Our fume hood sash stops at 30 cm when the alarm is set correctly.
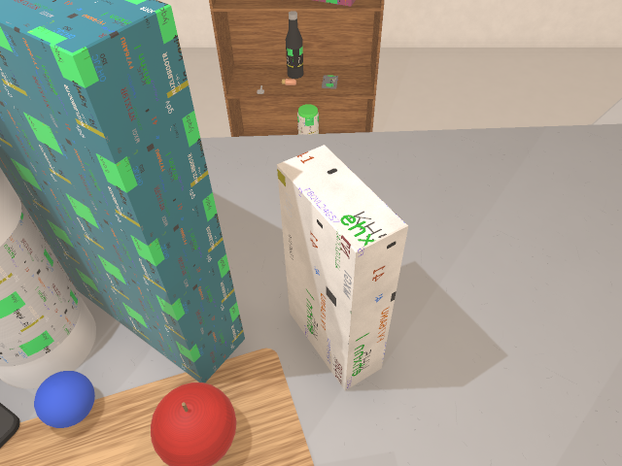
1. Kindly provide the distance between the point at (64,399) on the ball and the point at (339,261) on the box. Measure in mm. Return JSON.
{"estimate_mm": 237}
